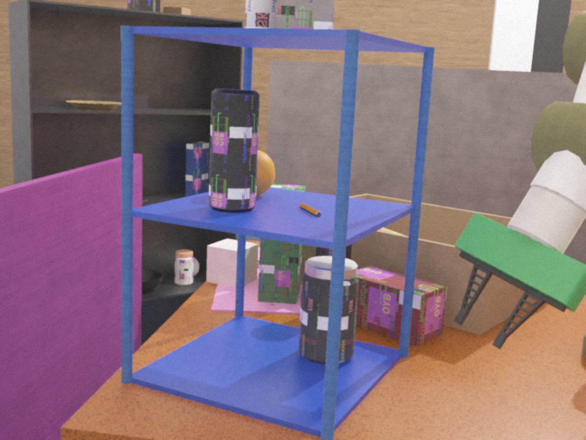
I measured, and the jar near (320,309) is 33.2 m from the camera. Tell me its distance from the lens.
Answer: 33.2 m can't be right. It looks like about 33.2 in.
